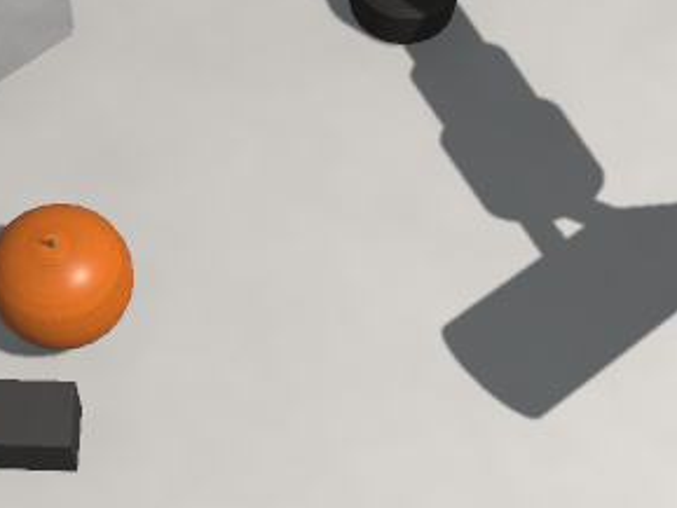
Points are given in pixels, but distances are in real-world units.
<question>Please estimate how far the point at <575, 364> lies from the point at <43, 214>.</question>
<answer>Roughly 12.5 inches</answer>
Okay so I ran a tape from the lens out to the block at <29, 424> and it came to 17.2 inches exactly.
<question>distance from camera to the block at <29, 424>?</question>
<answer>17.2 inches</answer>
